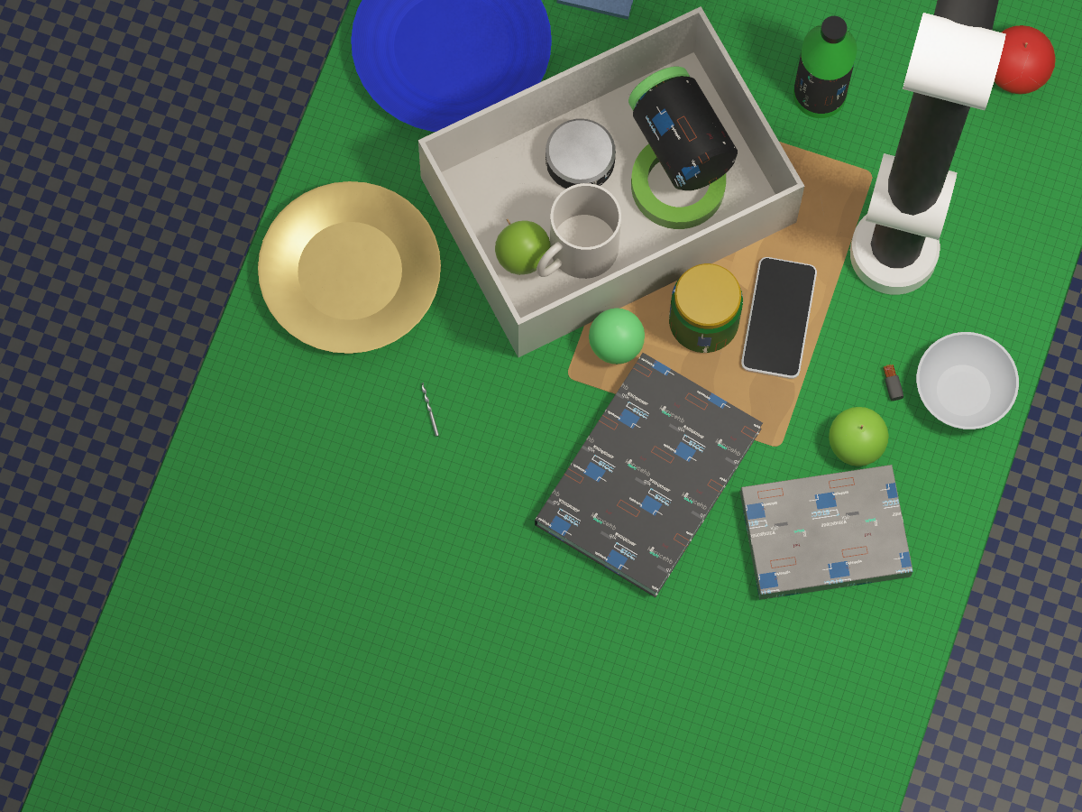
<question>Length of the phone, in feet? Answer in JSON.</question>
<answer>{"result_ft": 0.5}</answer>
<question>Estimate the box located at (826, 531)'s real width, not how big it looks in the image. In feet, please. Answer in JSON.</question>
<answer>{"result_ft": 0.6}</answer>
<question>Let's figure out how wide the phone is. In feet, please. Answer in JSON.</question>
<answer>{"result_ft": 0.2}</answer>
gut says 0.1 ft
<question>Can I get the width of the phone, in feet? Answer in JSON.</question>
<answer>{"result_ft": 0.2}</answer>
